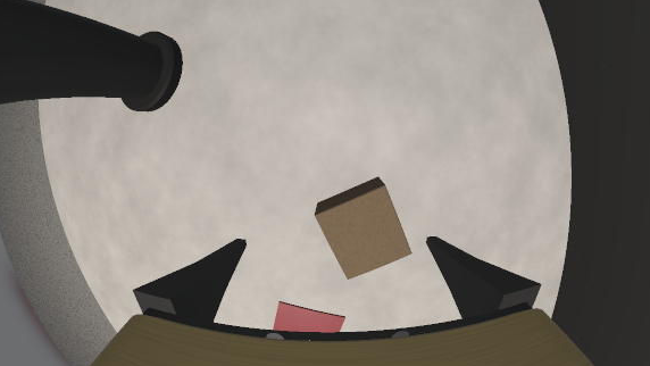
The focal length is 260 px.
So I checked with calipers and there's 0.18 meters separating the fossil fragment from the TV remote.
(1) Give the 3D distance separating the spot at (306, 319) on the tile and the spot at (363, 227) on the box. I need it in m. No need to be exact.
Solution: about 0.15 meters
